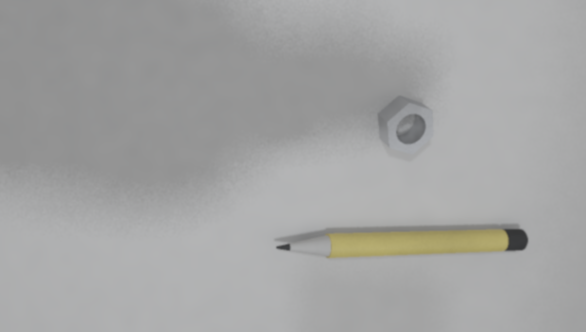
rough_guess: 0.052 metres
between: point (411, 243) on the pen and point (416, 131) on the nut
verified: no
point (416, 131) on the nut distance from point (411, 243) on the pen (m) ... 0.042
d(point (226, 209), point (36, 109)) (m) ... 0.064
